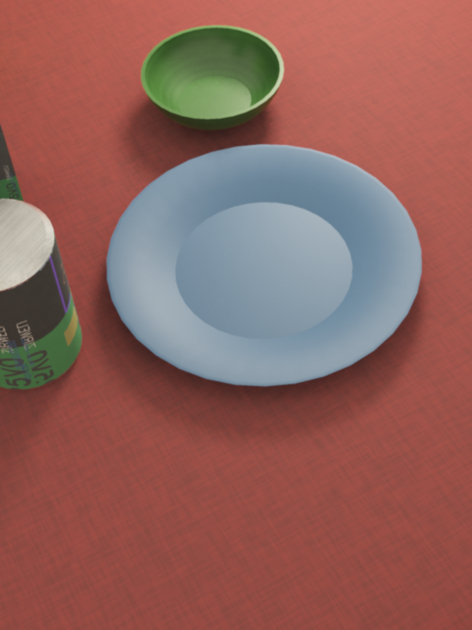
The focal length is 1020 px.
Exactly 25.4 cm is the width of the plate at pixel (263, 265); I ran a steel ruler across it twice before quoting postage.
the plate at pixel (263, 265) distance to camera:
84.8 cm
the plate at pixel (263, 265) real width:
25.4 cm
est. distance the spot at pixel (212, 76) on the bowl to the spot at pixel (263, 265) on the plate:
24.5 cm
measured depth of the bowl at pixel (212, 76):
99.5 cm
